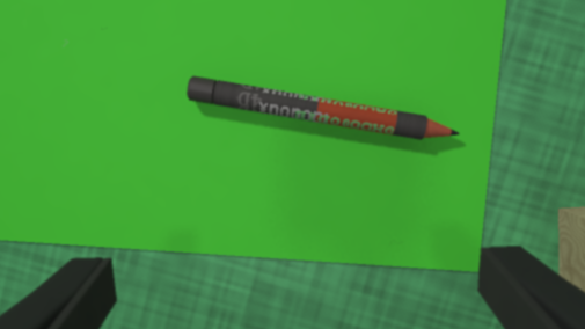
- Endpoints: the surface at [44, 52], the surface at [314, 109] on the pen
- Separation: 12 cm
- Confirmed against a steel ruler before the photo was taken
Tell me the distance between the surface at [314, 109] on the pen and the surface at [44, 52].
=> 12 cm
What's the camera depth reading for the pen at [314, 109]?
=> 22.7 cm
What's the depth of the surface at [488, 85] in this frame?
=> 23.4 cm
